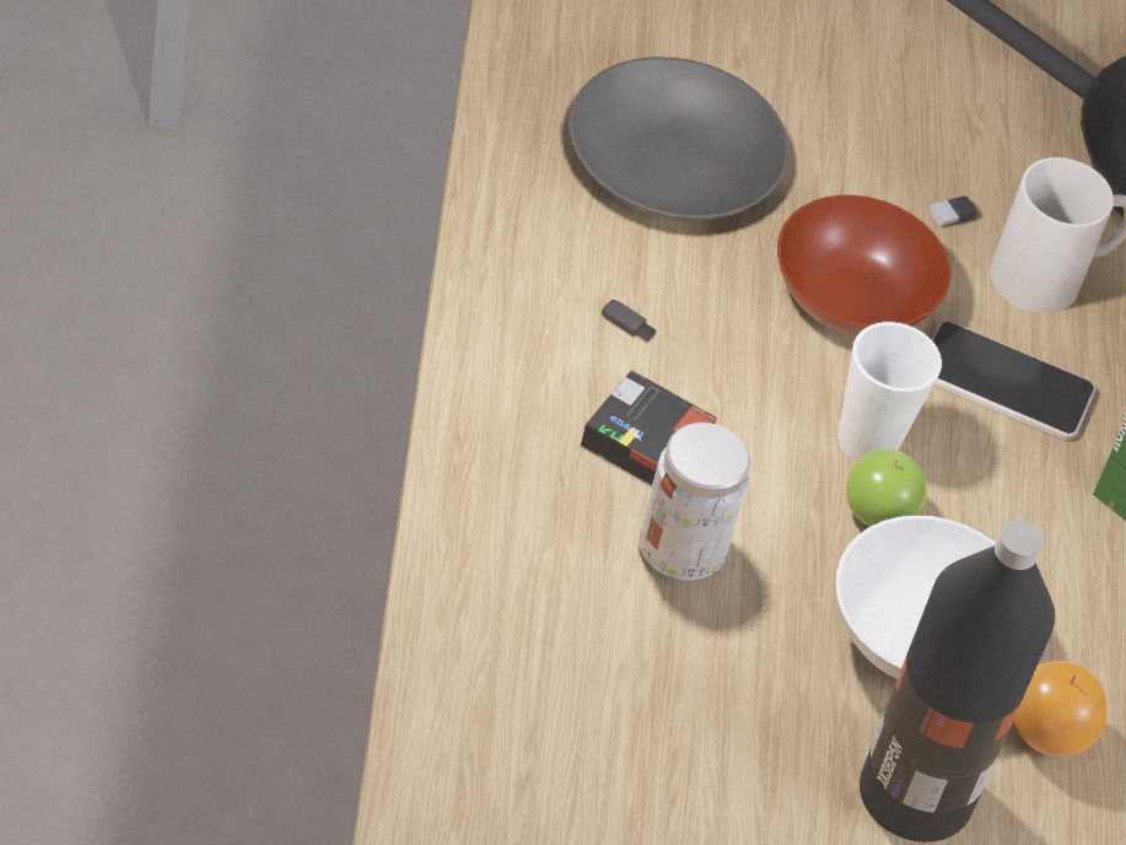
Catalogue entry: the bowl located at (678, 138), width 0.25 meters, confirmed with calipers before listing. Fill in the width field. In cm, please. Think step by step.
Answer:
True size ~ 25.0 cm, as given
So the width is 25.0 cm.
